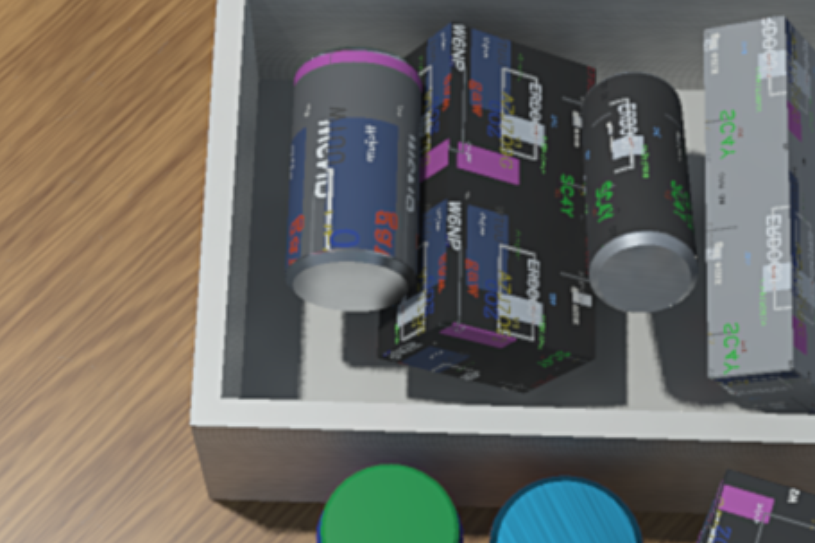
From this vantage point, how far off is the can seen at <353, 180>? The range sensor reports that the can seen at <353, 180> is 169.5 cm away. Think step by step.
Distance ~ 169.5 cm (from the question)
There's nothing to calculate: the depth is 169.5 cm.
